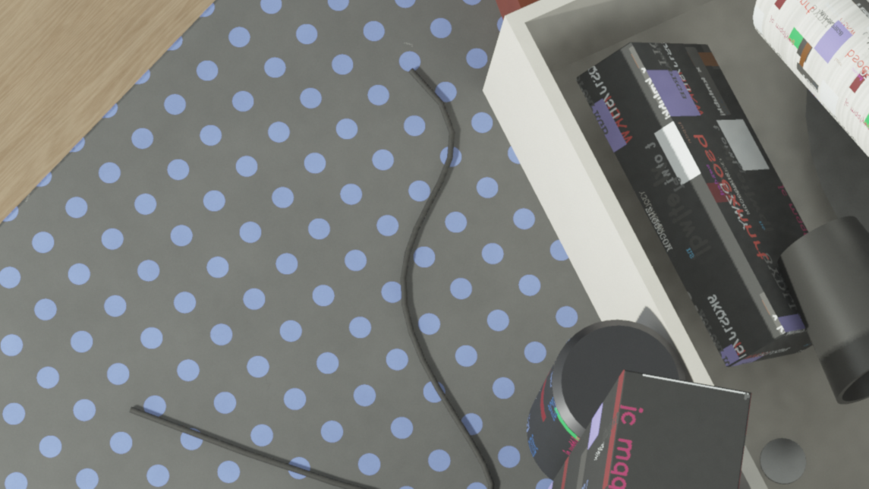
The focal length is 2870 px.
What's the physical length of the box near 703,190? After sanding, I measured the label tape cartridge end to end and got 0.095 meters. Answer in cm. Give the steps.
Distance ≈ 148.2 cm
Opposite edges: (632, 41), (795, 352)
Size in pixels = √((795 - 632)² + (352 - 41)²) = 351 px
Actual size = distance × size in pixels / focal length = 148.2 × 351 / 2870 = 18.1 cm
